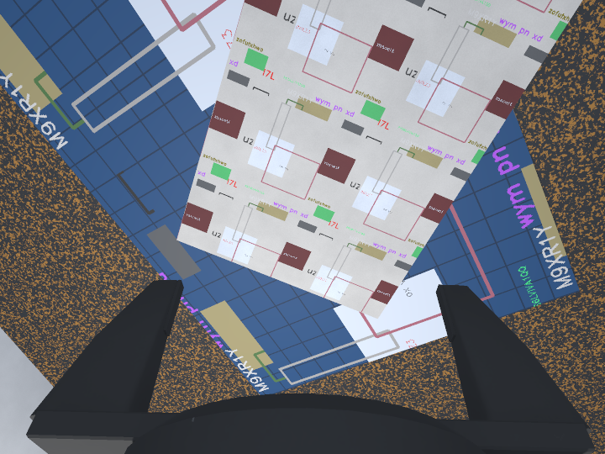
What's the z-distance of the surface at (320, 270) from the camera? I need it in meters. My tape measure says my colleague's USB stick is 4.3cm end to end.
0.382 meters

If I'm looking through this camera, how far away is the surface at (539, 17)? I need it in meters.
0.272 meters

